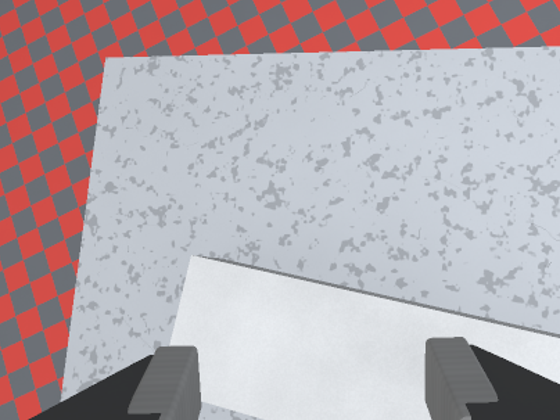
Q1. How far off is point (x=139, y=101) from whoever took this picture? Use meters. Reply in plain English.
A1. That's 0.271 m.

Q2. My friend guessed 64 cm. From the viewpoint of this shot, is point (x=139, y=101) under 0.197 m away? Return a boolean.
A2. false

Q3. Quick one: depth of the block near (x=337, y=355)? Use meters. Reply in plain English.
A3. Roughly 0.203 m from the viewpoint.

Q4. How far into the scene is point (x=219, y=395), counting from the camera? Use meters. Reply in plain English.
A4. Estimated at 0.213 m.

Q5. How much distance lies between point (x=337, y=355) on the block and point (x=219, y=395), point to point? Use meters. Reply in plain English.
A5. It comes to 0.045 m.

